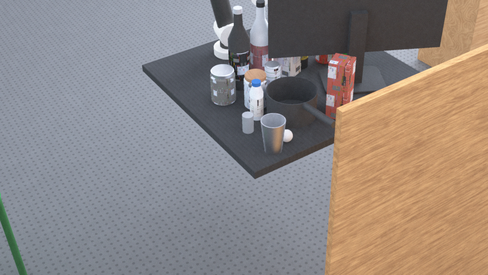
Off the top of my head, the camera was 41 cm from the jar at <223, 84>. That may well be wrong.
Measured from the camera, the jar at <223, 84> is 215 cm away.
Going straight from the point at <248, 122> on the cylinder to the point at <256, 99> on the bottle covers 9 cm.
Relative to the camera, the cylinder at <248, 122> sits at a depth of 206 cm.
